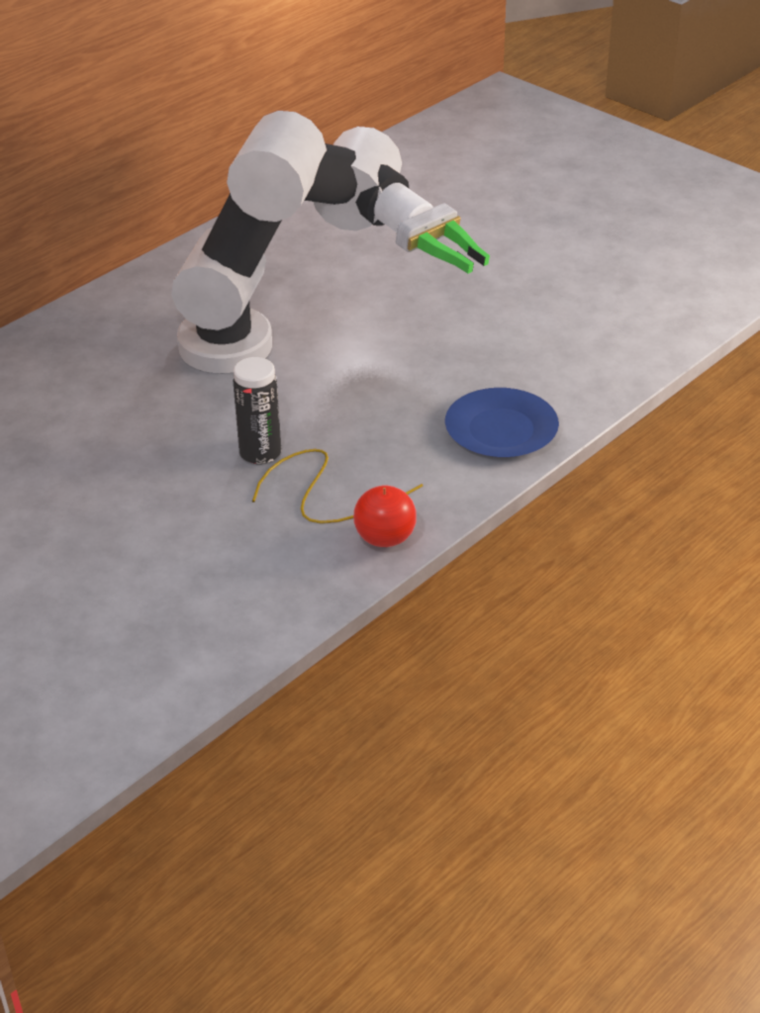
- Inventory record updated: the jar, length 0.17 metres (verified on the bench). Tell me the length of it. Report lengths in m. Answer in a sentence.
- I'll go with the given 0.17 metres.
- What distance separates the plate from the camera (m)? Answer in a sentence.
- That's 2.58 metres.
